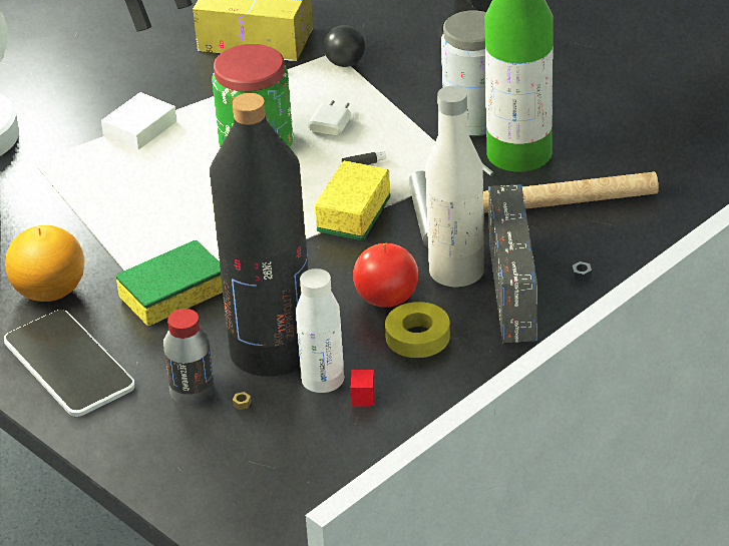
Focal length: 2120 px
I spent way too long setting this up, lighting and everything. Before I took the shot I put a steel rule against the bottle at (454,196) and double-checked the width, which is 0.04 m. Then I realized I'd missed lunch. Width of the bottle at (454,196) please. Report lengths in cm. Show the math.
True size = 4.0 cm, as given
No estimate is needed, so the answer is 4.0 cm.
